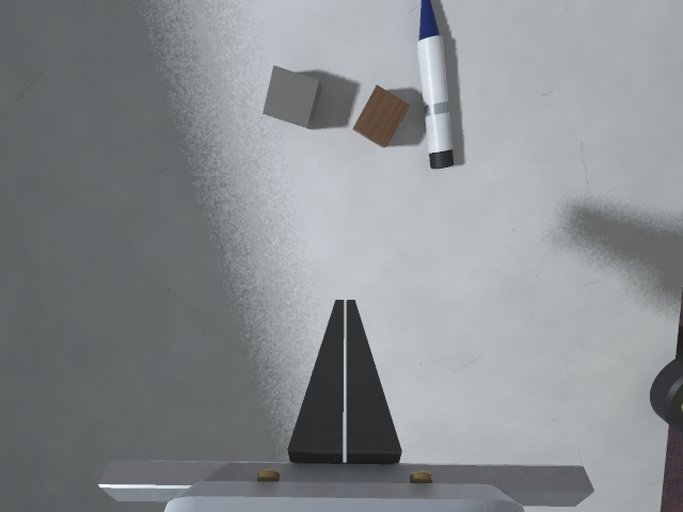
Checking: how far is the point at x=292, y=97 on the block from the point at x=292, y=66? Roughly 4.2 centimetres.
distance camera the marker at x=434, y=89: 26.4 centimetres from the camera.
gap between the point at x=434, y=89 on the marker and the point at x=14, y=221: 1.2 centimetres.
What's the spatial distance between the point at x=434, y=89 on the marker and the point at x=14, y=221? 1.2 centimetres can't be right. It looks like about 37.5 centimetres.
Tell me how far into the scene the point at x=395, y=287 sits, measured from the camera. Its depth is about 33.1 centimetres.
